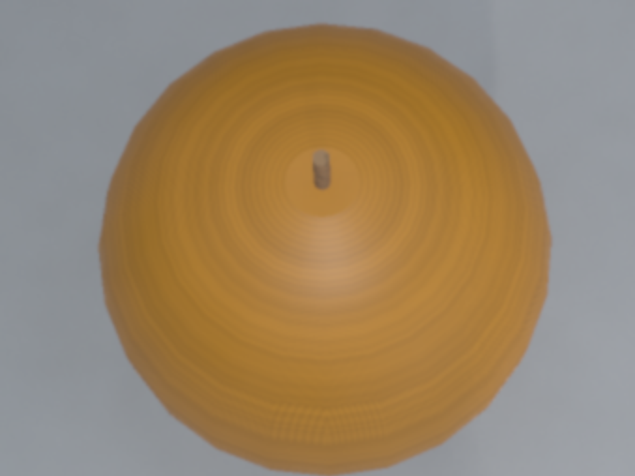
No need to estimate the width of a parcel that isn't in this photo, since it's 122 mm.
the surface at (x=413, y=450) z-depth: 237 mm
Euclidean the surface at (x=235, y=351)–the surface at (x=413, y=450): 38 mm
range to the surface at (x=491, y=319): 224 mm
